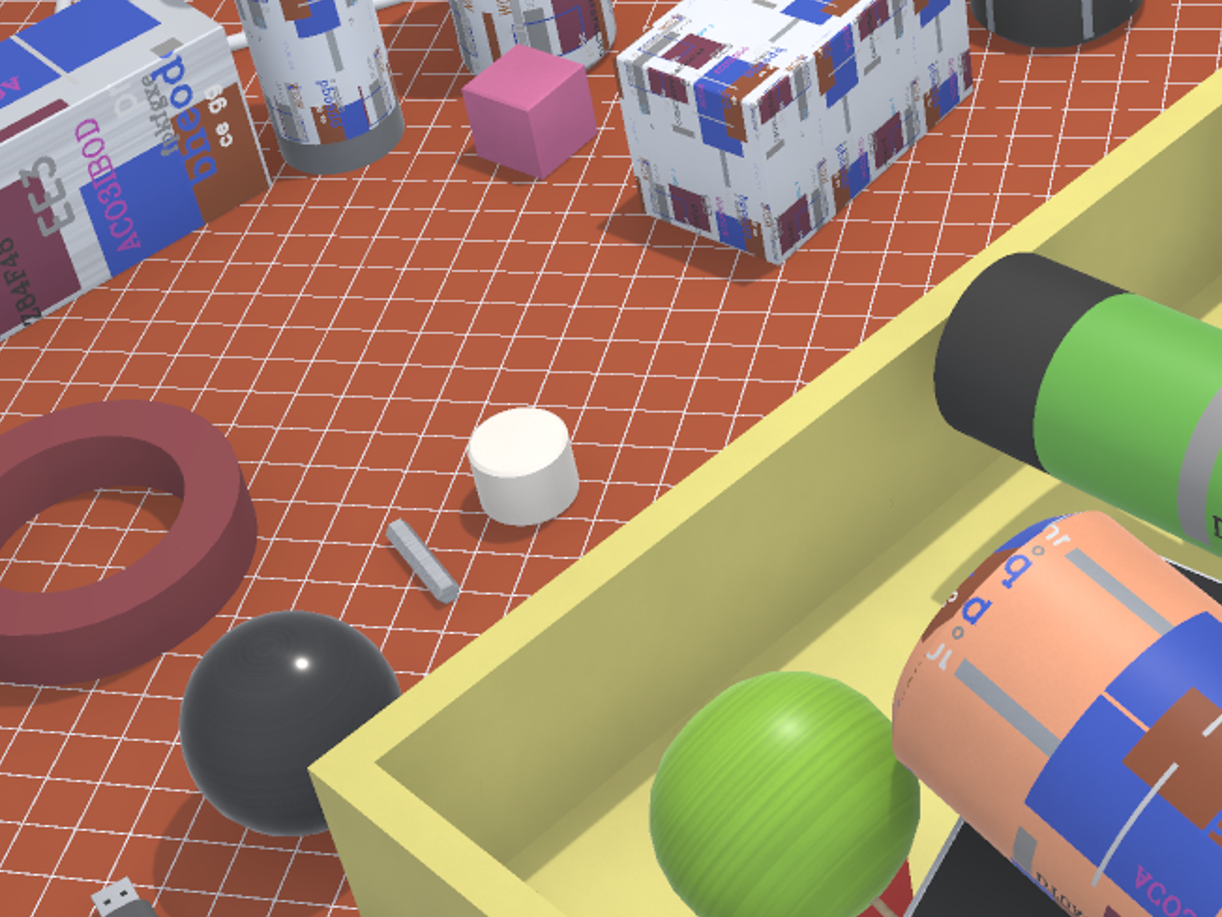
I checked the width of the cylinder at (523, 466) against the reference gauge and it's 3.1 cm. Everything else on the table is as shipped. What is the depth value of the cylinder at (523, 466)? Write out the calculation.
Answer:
Actual span ≈ 3.1 cm (as stated)
Edge pixels: (474, 479), (572, 454)
Apparent span = √((572 - 474)² + (479 - 454)²) = 101 px
Focal length ≈ 2610 px
Depth = focal length · actual span / apparent span = 2610 · 3.1 / 101 = 80.1 cm
